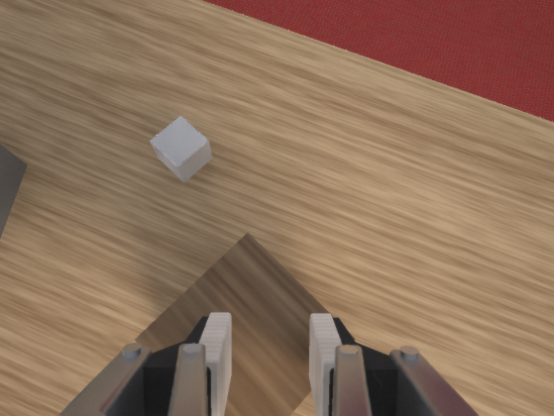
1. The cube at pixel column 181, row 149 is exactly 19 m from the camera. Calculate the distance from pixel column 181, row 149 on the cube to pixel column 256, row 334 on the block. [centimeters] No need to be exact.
Approximately 10 cm
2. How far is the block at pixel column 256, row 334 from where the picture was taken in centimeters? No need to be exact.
Approximately 13 cm
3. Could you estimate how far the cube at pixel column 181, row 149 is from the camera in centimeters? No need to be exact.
19 m can't be right. It looks like about 19 cm.
